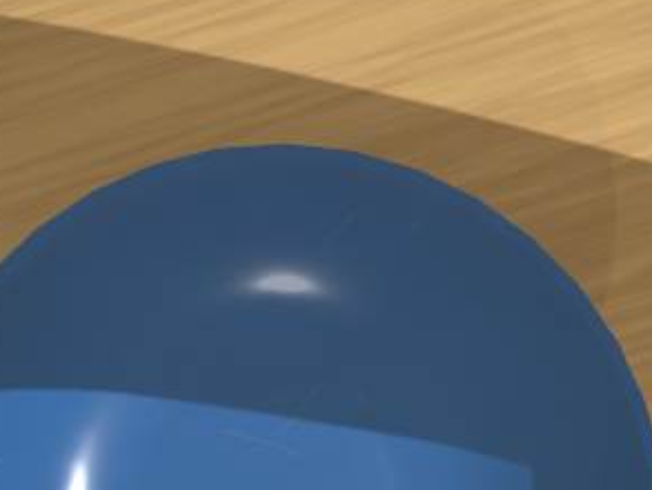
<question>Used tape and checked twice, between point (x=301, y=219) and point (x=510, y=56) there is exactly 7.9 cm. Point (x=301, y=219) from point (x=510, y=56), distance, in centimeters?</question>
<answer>7.9 centimetres</answer>
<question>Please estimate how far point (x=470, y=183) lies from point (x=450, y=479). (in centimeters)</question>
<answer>Around 7.9 centimetres</answer>
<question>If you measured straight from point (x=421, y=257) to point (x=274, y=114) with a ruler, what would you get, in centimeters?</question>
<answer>Around 5.8 centimetres</answer>
